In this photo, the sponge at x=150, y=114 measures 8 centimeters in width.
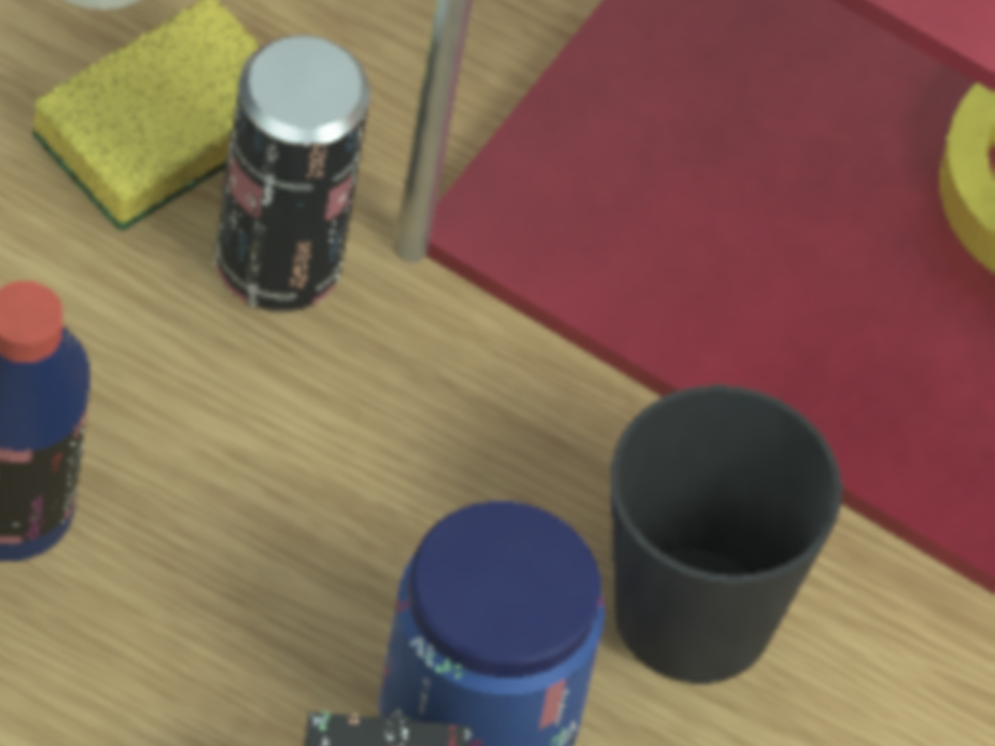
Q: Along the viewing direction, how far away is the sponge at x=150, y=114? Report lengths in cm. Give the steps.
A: True size = 8.0 cm (your figure)
Opposite edges: (67, 173), (241, 67)
Size in the image = √((241 − 67)² + (173 − 67)²) = 204 px
Focal length ≈ 8650 px
Distance from the camera = focal length × true size / size in the image = 8650 × 8.0 / 204 = 339.2 cm
